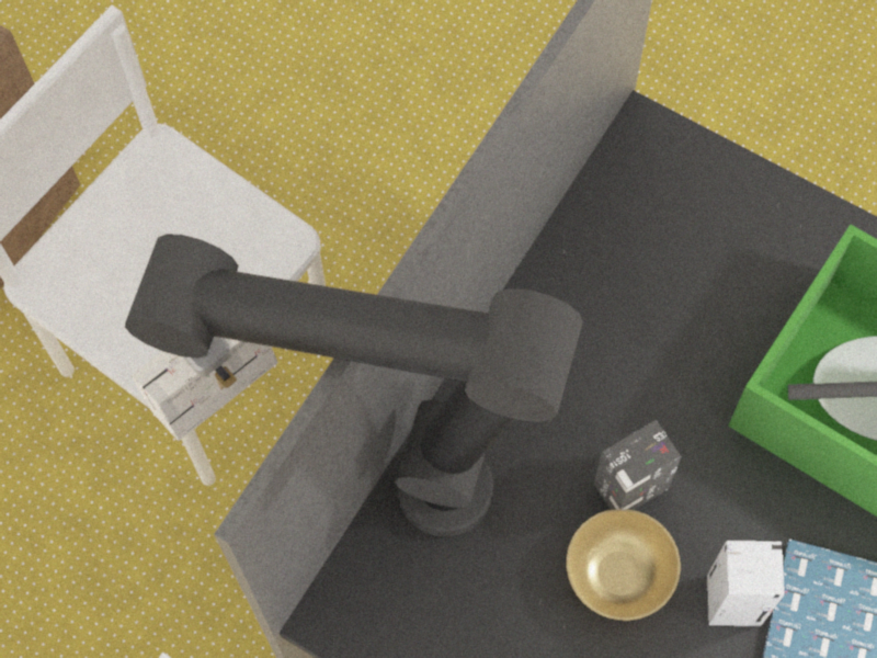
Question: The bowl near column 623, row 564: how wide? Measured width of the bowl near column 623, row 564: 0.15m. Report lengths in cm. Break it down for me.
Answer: Real size = 15.0 cm (from the question)
Answer: 15.0 cm
